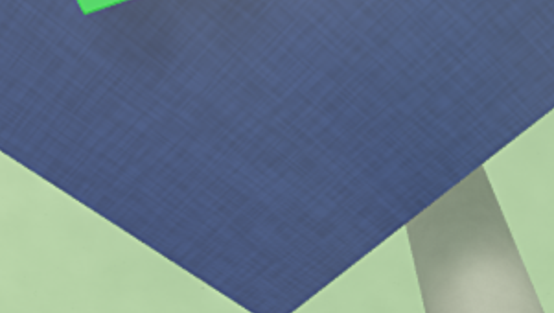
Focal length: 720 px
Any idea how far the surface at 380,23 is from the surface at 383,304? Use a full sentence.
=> Taking depth into account, the surface at 380,23 and the surface at 383,304 are 1308 millimetres apart.
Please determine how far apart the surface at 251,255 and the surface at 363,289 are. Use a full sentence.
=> The surface at 251,255 and the surface at 363,289 are 1169 millimetres apart.
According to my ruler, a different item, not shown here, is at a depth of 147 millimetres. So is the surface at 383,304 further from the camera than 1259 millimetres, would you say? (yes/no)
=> yes
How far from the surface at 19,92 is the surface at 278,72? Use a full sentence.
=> Going straight from the surface at 278,72 to the surface at 19,92 covers 140 millimetres.
